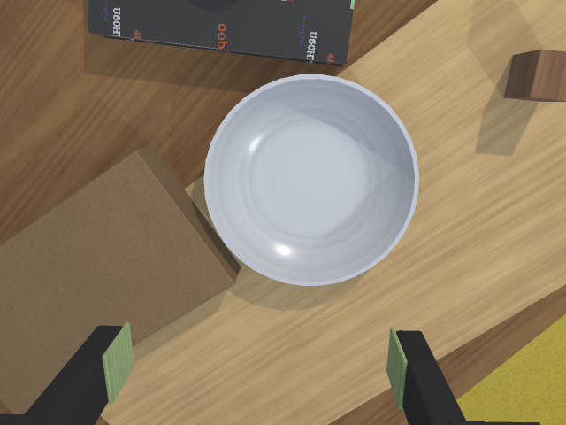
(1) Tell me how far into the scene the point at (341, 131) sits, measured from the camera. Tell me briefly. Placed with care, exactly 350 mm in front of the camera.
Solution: The point at (341, 131) sits 350 mm from the camera.
